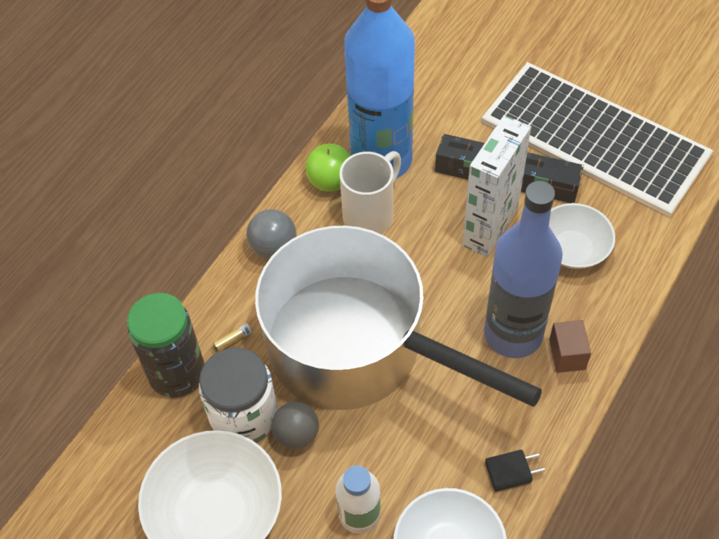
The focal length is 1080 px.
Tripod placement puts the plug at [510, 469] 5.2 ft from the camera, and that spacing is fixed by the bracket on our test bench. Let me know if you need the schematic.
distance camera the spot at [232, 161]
10.7 ft.
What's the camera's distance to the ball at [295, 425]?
5.2 ft.
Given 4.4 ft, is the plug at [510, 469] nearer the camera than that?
Nope.
